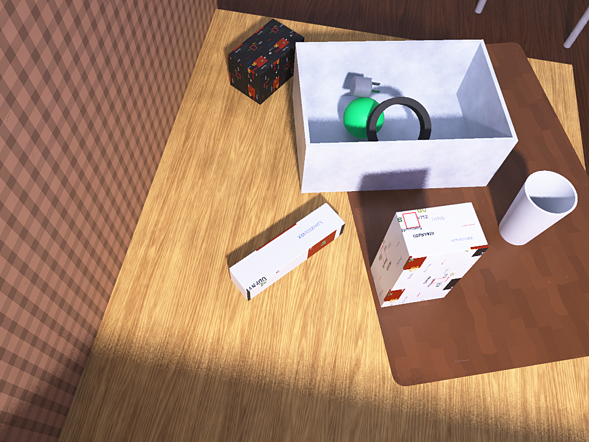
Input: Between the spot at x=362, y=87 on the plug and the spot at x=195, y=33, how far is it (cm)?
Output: 31.7cm
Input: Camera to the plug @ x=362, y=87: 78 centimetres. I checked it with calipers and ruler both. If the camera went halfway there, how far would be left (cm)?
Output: 39cm
